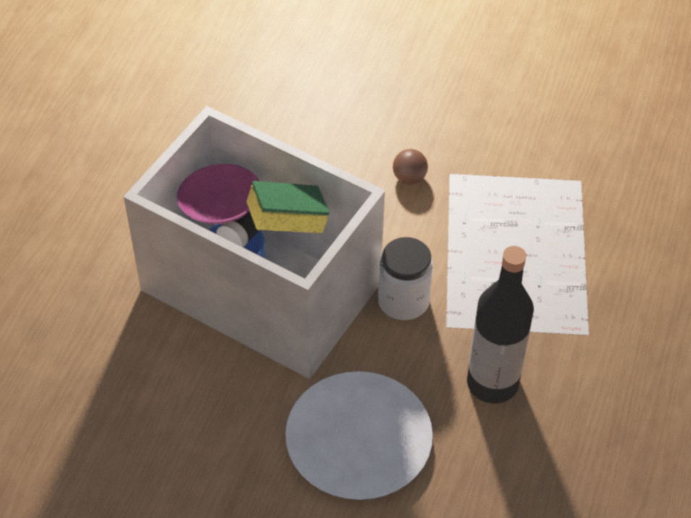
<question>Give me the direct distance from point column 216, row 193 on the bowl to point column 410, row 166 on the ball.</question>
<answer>Roughly 33 centimetres.</answer>
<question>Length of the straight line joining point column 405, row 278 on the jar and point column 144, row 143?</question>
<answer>I get 55 centimetres.</answer>
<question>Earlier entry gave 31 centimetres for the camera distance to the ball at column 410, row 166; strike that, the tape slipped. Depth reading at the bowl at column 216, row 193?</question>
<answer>Looks like 206 centimetres.</answer>
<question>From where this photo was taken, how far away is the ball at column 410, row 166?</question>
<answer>The ball at column 410, row 166 sits about 222 centimetres away.</answer>
